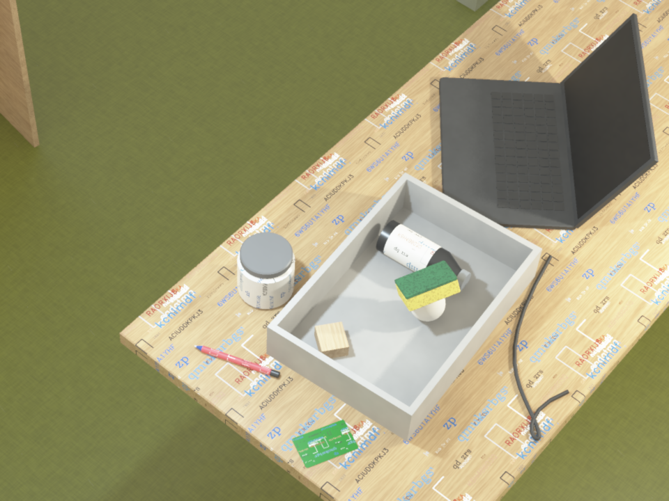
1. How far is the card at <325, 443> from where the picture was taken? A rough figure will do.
About 2.2 metres from the camera.
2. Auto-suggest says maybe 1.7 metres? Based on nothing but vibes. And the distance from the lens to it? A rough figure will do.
Maybe 2.2 metres.
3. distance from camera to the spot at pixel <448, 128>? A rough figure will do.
Looks like 2.6 metres.
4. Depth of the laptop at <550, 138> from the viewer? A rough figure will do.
Somewhere near 2.6 metres.
